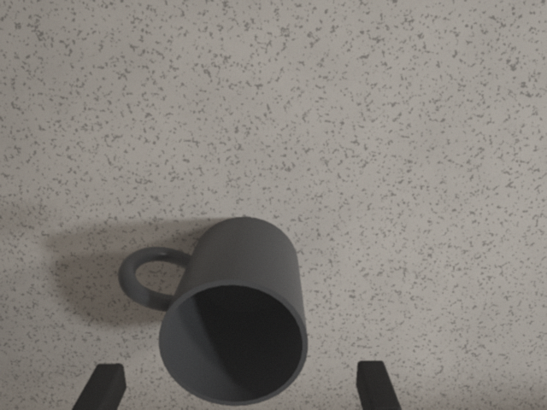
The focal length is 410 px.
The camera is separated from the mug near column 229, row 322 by 30.4 cm.
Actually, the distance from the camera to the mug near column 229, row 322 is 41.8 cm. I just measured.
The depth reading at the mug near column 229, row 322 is 41.8 cm.
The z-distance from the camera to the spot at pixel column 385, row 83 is 37.2 cm.
